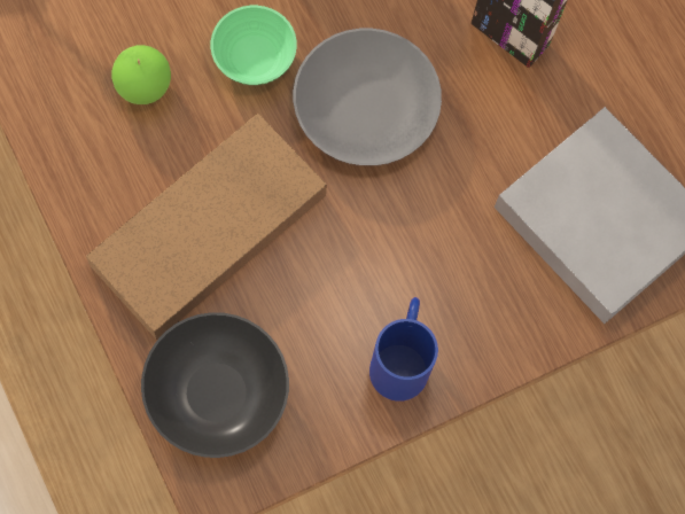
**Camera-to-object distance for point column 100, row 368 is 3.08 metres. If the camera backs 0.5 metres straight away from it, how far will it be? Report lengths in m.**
3.58

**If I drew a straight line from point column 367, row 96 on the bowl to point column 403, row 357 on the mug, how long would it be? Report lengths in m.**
0.38

